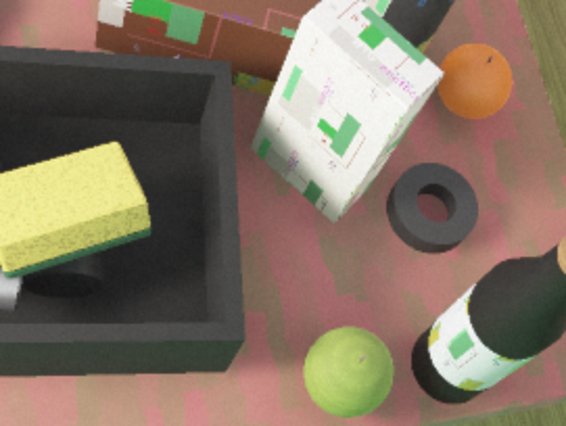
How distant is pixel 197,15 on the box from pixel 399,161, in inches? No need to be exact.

8 in

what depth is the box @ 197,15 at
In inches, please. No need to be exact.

30 in

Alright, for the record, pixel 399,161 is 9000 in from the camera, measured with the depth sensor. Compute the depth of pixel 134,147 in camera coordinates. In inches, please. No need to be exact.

31 in

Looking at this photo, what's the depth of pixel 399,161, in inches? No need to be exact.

I think there's been a mix-up: it looks like 33 in, not 9000 in.

